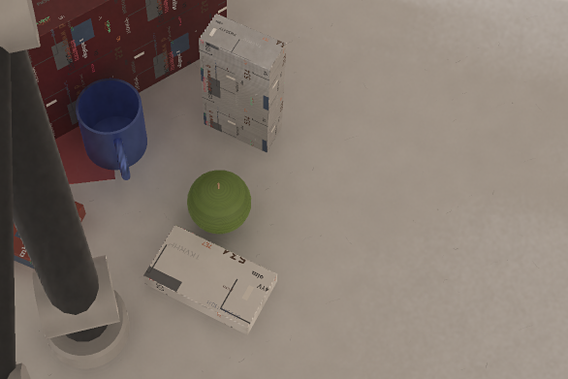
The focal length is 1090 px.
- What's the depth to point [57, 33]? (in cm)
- Maybe 114.5 centimeters.
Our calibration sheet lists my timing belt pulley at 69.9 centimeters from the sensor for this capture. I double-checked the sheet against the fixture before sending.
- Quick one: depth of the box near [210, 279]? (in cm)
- Approximately 120.2 centimeters.
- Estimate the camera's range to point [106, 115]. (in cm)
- It's 131 centimeters away.
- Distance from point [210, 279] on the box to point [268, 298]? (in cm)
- Close to 6.8 centimeters.
